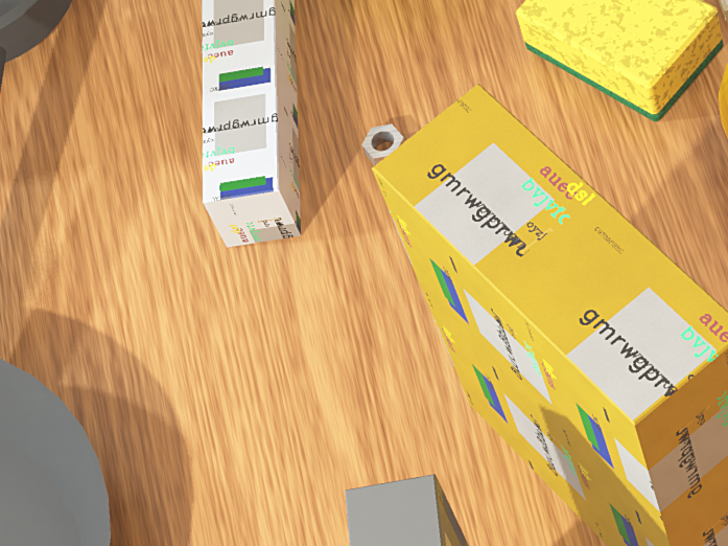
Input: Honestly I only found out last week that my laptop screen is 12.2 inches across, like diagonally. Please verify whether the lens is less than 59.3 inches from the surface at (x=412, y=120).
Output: yes
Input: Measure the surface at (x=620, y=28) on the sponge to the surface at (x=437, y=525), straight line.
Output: 14.8 inches
